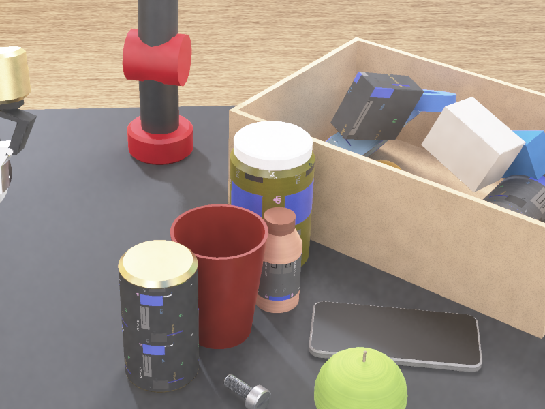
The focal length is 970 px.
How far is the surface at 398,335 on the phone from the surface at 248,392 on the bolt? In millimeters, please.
165 mm

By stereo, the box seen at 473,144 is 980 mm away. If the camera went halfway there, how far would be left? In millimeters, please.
490 mm

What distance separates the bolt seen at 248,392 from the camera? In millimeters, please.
829 mm

